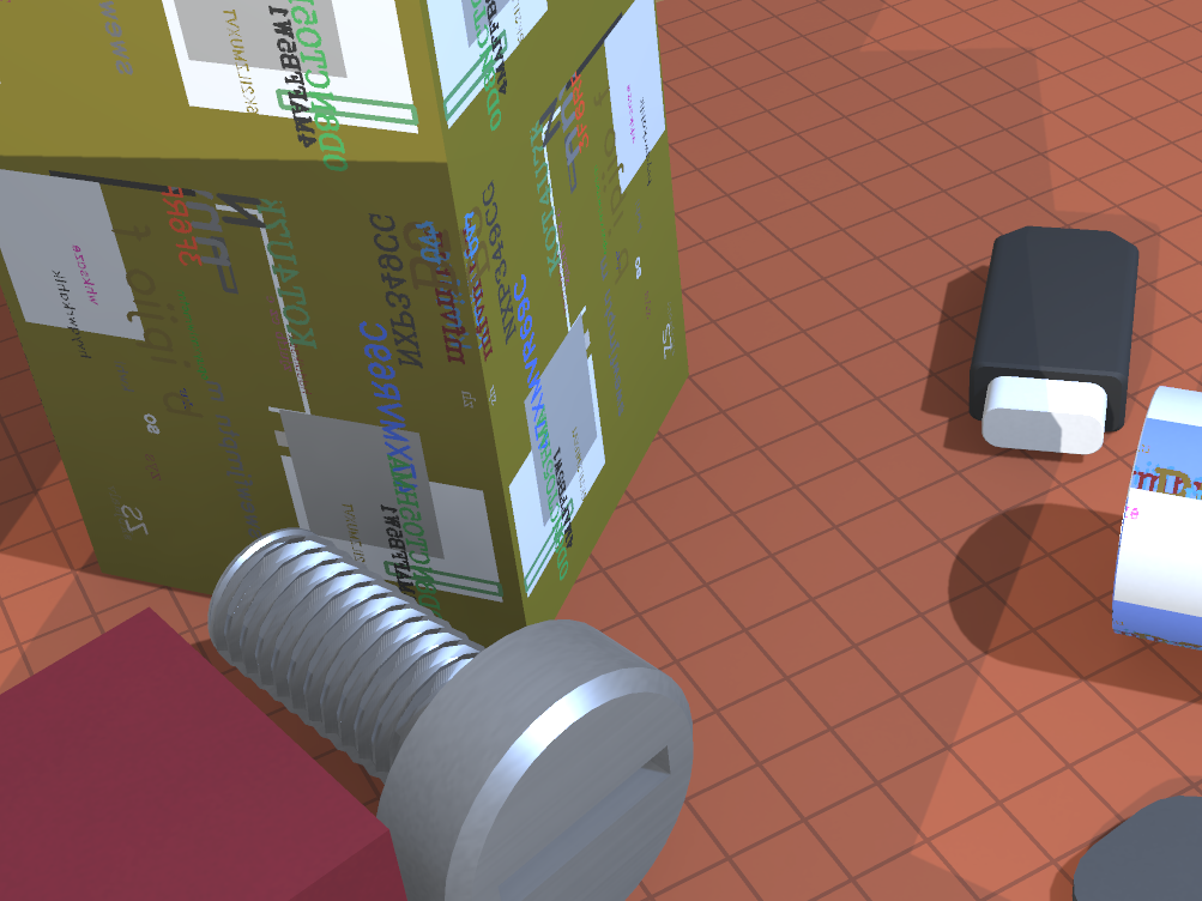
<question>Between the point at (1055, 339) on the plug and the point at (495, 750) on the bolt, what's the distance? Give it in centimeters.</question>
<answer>12.6 cm</answer>
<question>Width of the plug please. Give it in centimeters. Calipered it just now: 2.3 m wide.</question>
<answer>It looks closer to 2.3 cm, so I'd double-check that 2.3 m.</answer>
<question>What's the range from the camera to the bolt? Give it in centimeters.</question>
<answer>20.5 cm</answer>
